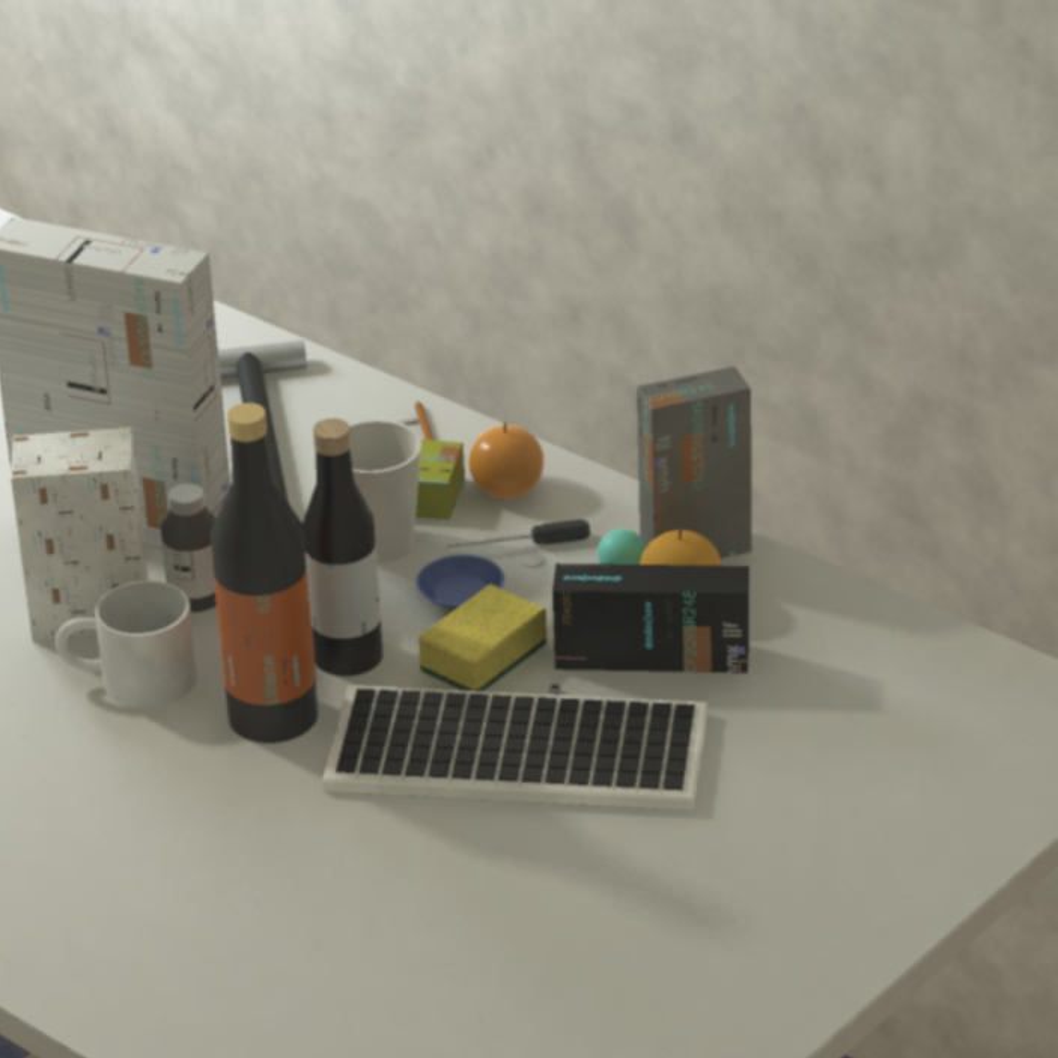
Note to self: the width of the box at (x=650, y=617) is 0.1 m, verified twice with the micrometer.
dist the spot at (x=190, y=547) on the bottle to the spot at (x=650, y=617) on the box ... 0.4 m
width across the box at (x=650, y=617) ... 0.1 m
